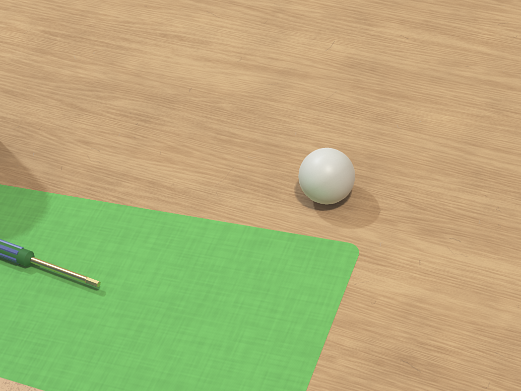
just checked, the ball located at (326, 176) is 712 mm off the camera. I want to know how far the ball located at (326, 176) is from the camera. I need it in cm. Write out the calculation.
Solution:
Depth = 71.2 cm (your figure)
There's nothing to calculate: the depth is 71.2 cm.
